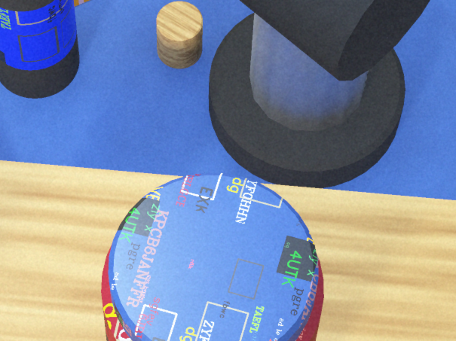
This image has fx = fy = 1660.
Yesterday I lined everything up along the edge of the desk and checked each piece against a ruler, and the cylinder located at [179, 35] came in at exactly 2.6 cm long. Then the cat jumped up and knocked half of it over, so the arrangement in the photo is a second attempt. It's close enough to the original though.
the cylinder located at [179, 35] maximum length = 2.6 cm
